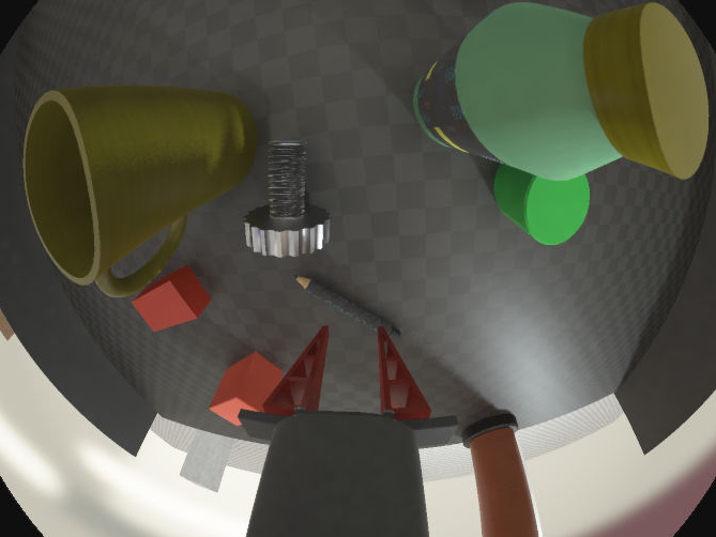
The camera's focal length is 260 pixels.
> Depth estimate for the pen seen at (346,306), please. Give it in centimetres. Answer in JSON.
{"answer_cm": 18.5}
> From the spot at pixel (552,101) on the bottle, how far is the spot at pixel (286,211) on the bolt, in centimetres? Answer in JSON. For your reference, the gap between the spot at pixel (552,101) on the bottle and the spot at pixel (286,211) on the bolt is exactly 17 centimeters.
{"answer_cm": 17}
